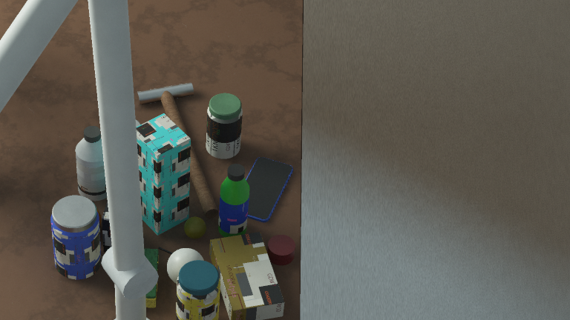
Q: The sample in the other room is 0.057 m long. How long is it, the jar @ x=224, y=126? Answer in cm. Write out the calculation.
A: Depth ~ 243.1 cm
Edge pixels: (223, 158), (225, 93)
Size in the image = sqrt((225 - 223)**2 + (158 - 93)**2) = 65 px
Focal length ~ 1300 px
Actual size = depth * size in the image / focal length = 243.1 * 65 / 1300 = 12.2 cm
